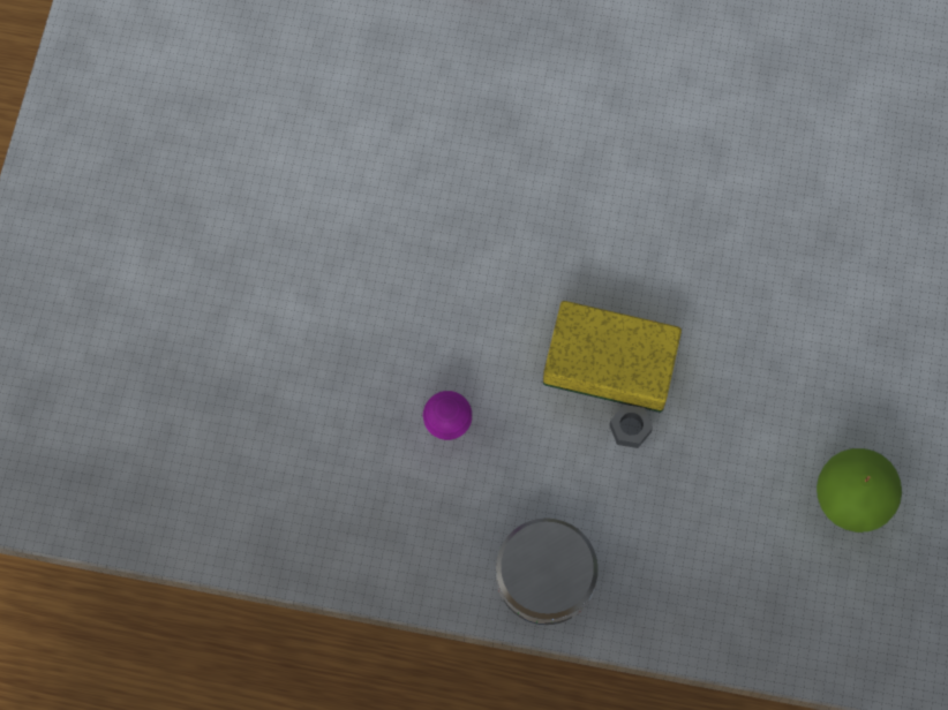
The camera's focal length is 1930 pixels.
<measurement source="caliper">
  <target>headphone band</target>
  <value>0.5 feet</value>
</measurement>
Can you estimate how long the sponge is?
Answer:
about 0.4 feet
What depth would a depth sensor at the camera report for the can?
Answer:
about 5.2 feet
